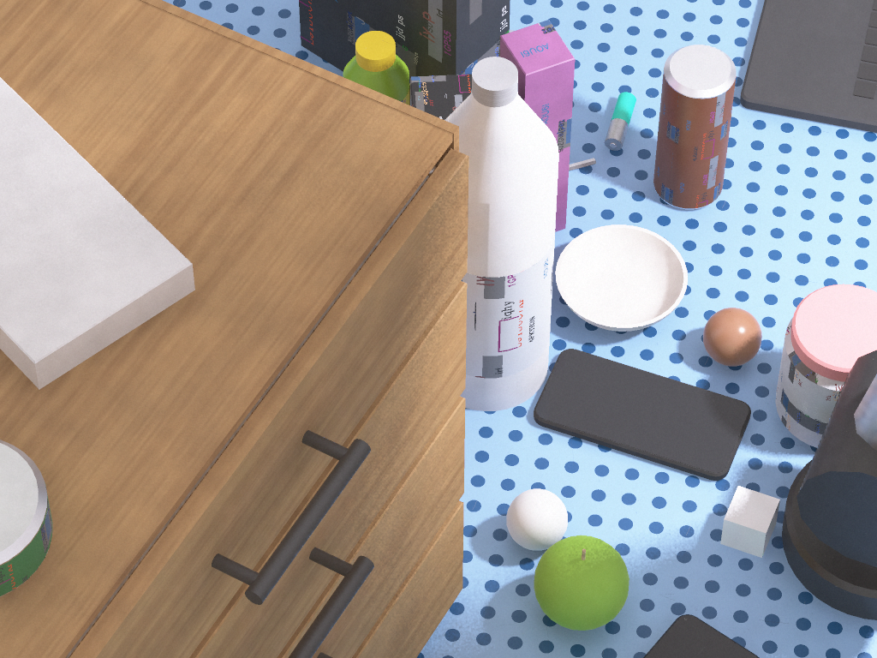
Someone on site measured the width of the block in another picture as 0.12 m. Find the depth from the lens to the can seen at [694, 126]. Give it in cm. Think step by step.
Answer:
Physical size ≈ 5.3 cm
Edges: (659, 122), (729, 131)
Size in the image = √((729 − 659)² + (131 − 122)²) = 71 px
Focal length ≈ 2940 px
Distance from the camera = focal length × physical size ÷ size in the image = 2940 × 5.3 ÷ 71 = 219.5 cm
